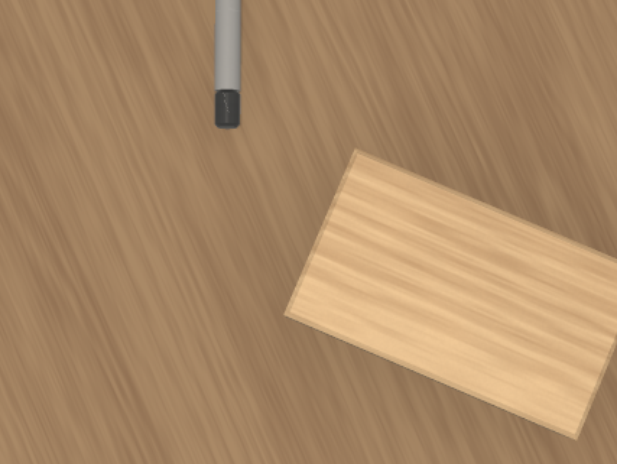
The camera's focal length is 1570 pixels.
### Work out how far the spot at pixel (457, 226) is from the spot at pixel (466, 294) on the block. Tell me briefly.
approx 2cm

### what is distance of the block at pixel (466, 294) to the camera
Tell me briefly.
Close to 44.9cm.

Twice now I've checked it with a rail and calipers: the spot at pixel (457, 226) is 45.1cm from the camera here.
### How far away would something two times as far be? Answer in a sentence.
That would be 90.2cm.

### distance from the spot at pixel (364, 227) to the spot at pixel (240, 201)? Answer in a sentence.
I get 5.1cm.

